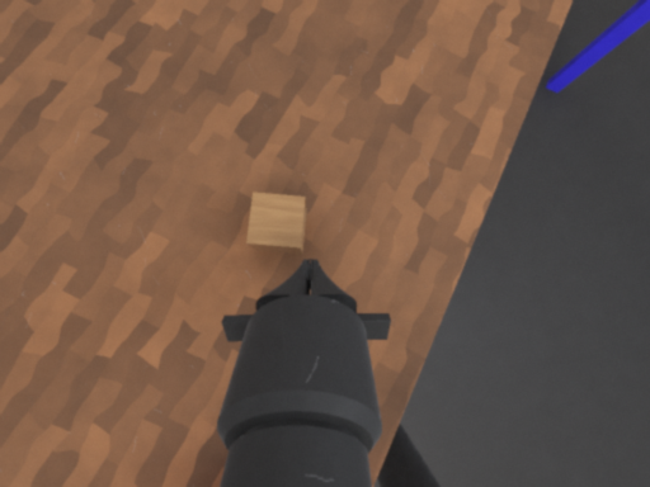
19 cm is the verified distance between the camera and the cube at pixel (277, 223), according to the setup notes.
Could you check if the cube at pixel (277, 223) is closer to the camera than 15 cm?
no

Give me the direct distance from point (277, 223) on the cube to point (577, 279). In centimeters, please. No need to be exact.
143 cm

